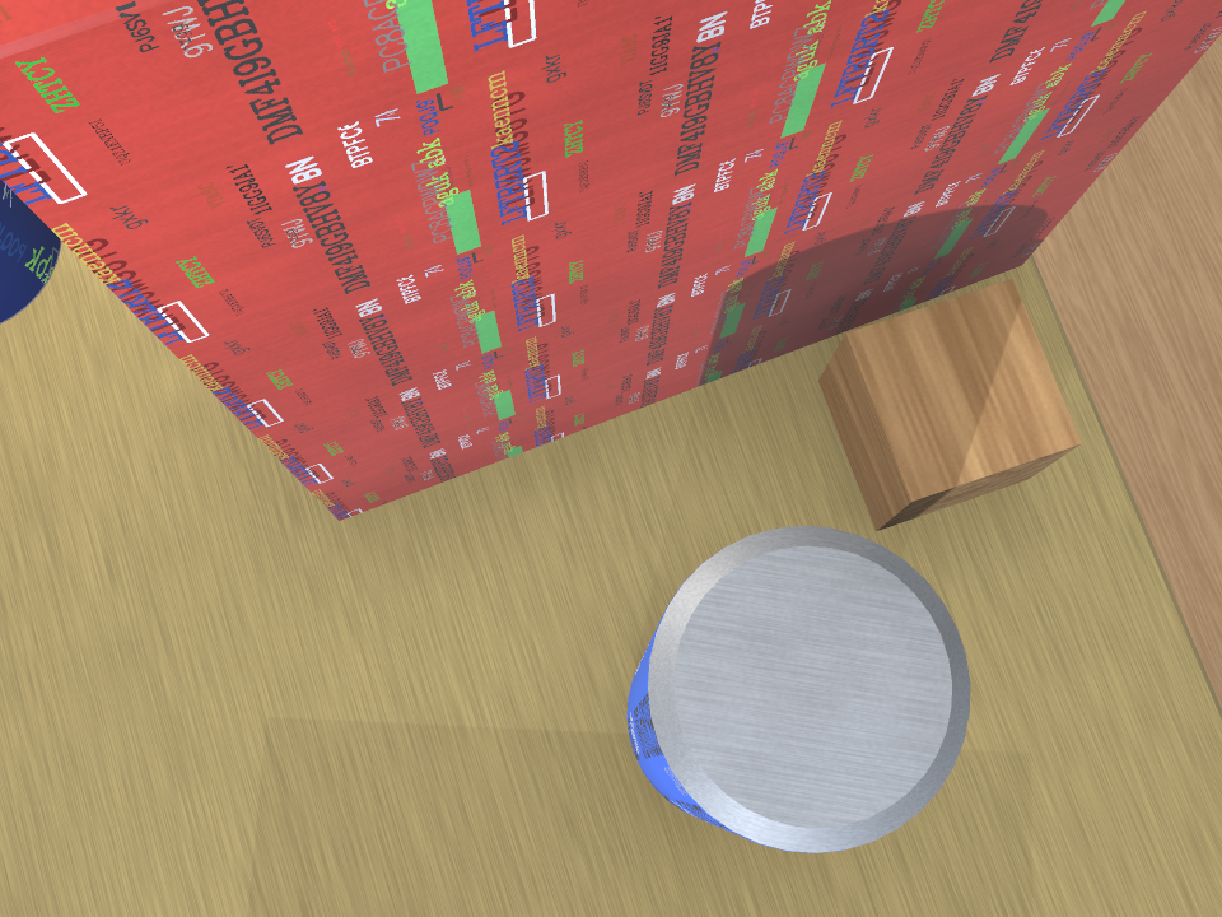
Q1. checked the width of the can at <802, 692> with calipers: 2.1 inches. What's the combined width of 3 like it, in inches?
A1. 6.3 inches

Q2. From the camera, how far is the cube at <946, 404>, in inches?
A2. 13.5 inches

